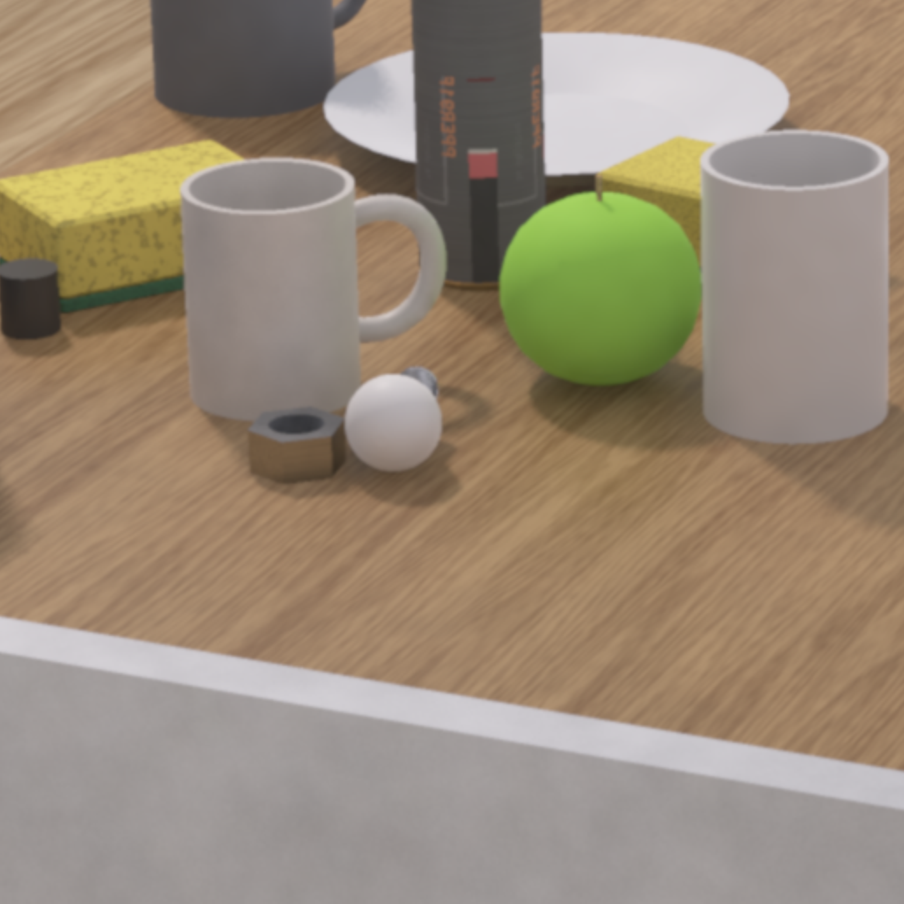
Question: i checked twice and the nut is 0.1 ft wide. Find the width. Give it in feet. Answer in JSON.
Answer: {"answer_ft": 0.1}

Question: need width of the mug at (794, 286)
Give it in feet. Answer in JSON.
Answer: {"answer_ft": 0.2}

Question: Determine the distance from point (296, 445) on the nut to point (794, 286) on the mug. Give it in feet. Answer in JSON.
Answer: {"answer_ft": 0.6}

